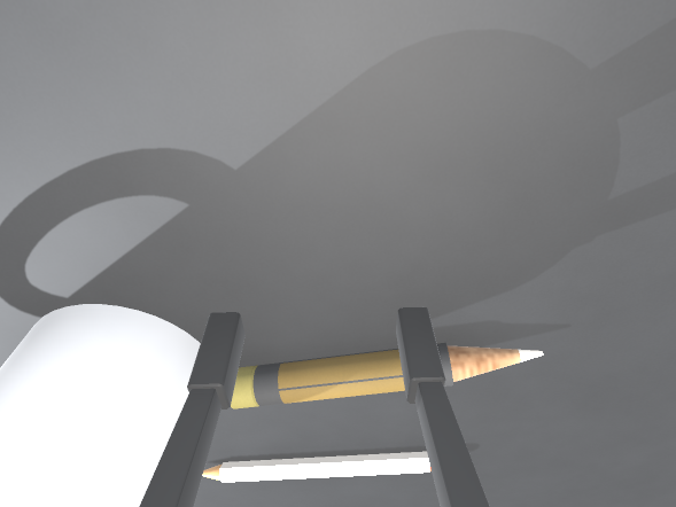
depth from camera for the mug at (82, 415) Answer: 12.2 centimeters
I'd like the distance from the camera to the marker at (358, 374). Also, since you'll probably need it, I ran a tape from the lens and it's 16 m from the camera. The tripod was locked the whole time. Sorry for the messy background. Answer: Roughly 15.5 centimeters. The 16 m figure must have the wrong number or unit.
